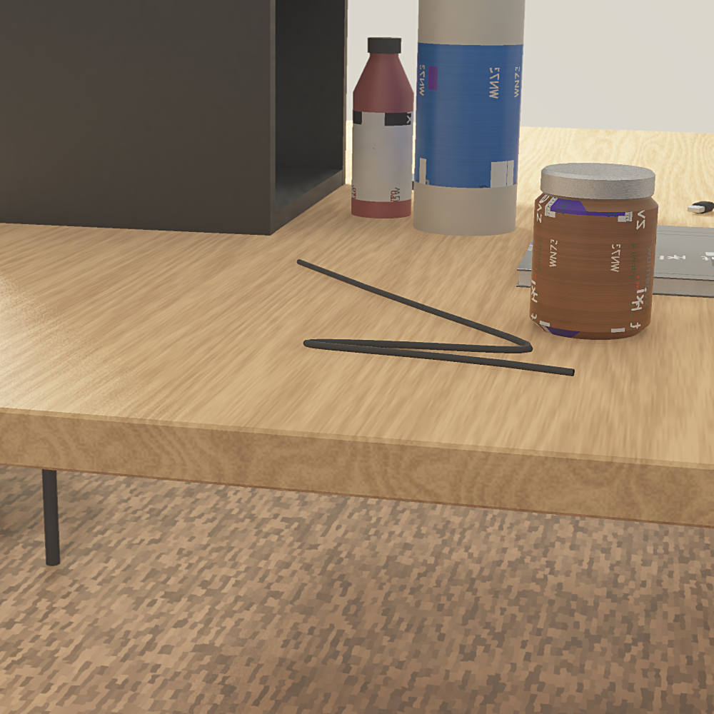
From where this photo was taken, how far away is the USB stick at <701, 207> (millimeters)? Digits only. 1312
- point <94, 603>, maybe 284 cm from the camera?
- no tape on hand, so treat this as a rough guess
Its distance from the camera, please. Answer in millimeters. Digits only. 2628
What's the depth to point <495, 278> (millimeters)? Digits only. 1015
